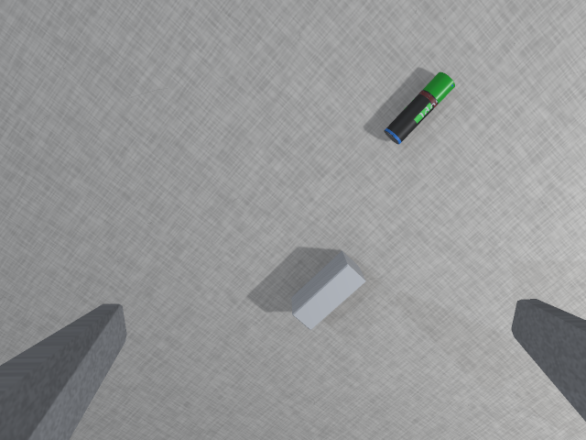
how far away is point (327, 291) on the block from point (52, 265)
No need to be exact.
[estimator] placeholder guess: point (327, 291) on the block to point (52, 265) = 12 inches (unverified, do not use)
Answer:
9 inches
